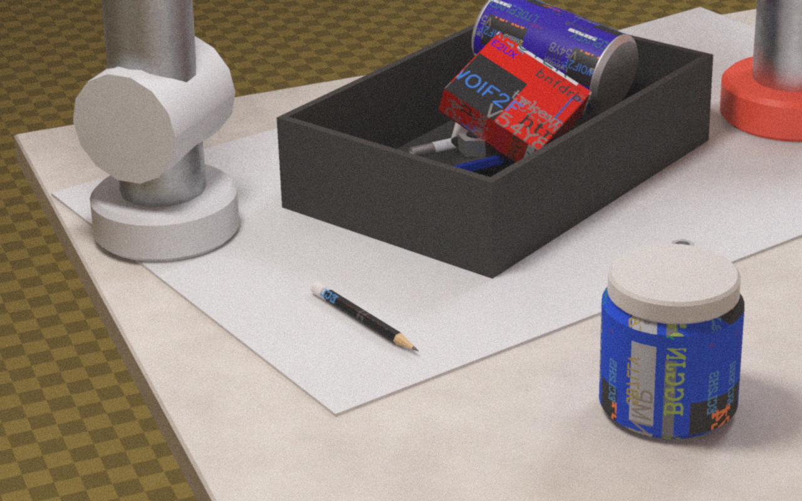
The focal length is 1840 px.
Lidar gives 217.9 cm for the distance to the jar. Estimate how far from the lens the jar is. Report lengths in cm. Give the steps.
Distance from the camera = 217.9 cm, as given
So the depth is 217.9 cm.
